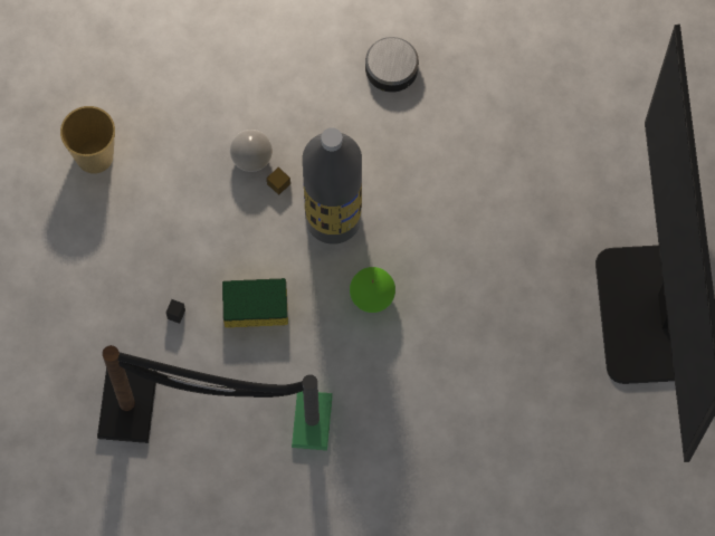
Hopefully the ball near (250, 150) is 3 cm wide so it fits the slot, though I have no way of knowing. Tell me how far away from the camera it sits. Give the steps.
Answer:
True span ~ 6.4 cm
Edge pixels: (230, 150), (272, 150)
Span in the image = 272 - 230 = 42 px
Focal length ~ 2170 px
Depth = focal length * true span / span in the image = 2170 * 6.4 / 42 = 330.7 cm
